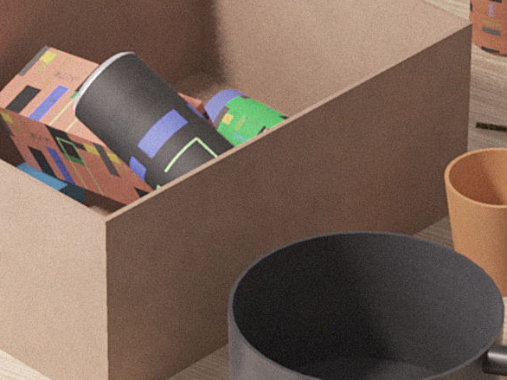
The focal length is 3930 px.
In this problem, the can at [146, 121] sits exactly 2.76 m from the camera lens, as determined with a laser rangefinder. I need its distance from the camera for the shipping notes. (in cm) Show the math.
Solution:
Depth = 276.0 cm (given)
There's nothing to calculate: the depth is 276.0 cm.
